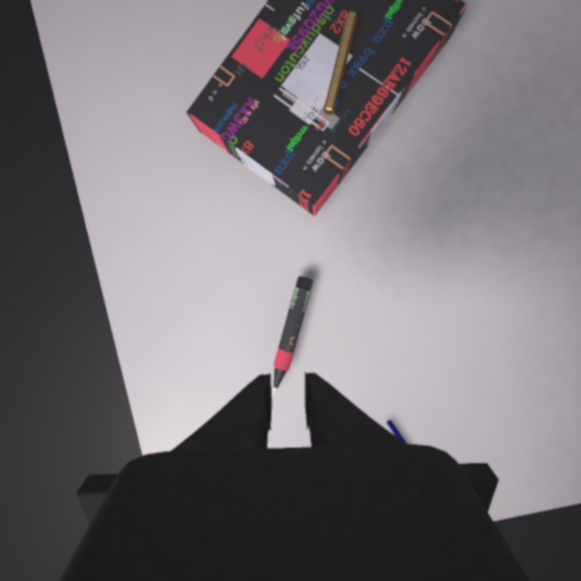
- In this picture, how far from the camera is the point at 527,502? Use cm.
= 23.5
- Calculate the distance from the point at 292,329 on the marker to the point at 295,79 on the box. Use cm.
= 19.1
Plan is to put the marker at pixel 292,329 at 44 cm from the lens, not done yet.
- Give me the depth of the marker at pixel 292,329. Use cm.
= 23.8
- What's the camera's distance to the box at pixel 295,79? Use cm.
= 22.5
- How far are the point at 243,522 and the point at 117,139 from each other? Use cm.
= 31.2
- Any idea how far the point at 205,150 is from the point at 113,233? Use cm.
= 11
